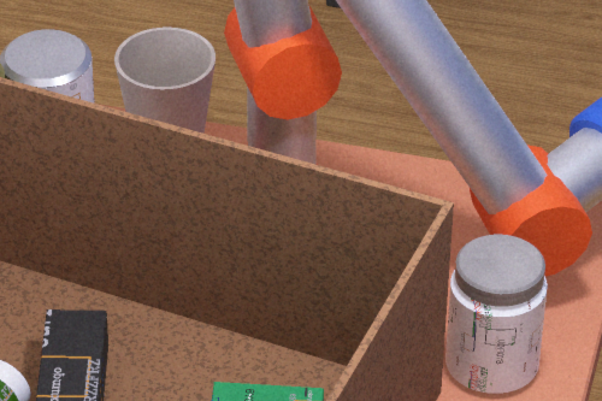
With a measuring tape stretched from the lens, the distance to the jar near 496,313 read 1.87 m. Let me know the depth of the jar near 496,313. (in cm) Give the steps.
Distance from the camera = 187.0 cm (as stated)
No estimate is needed, so the answer is 187.0 cm.
